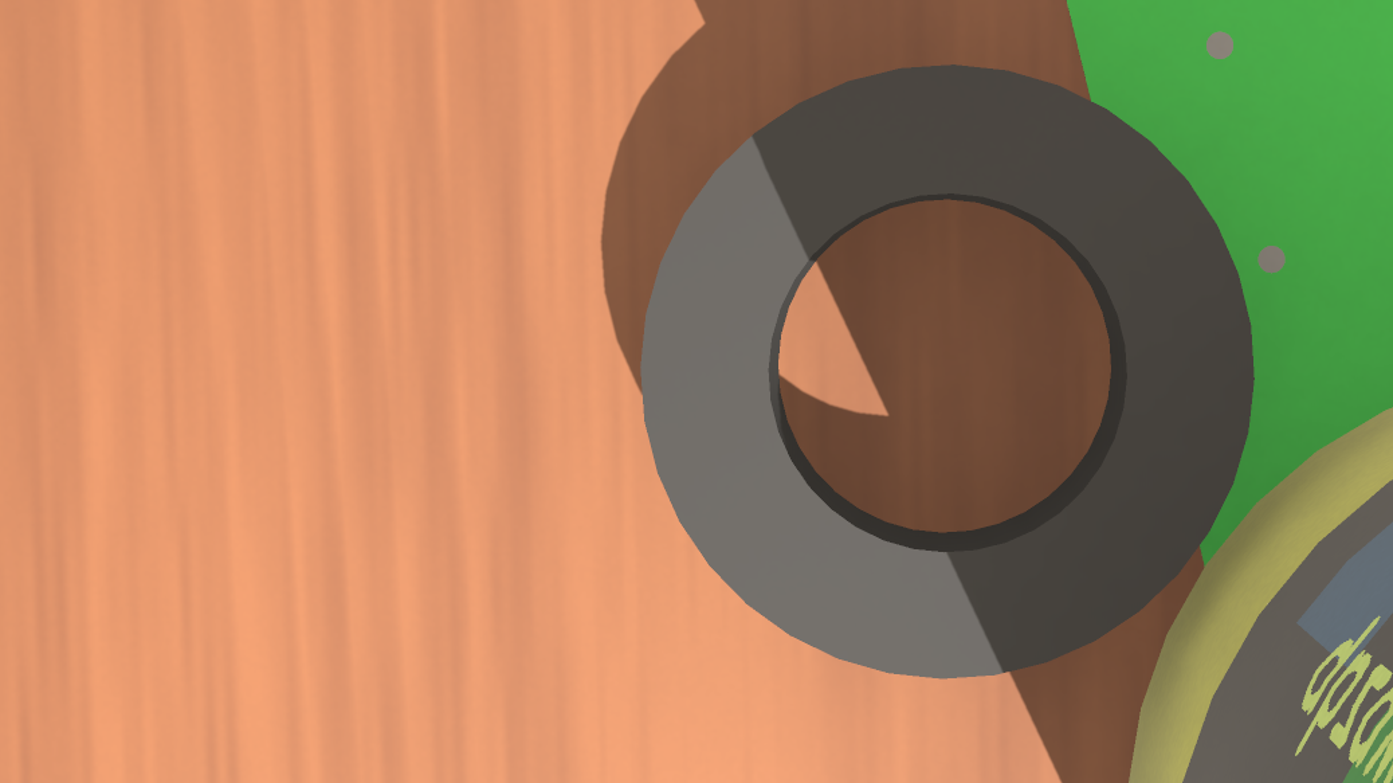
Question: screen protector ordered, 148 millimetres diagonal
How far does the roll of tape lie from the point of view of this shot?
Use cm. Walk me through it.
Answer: Physical span ≈ 5.5 cm
Edges: (692, 541), (1202, 201)
Span in the image = sqrt((1202 - 692)^2 + (541 - 201)^2) = 613 px
Focal length ≈ 2740 px
Distance = focal length * physical span / span in the image = 2740 * 5.5 / 613 = 24.6 cm
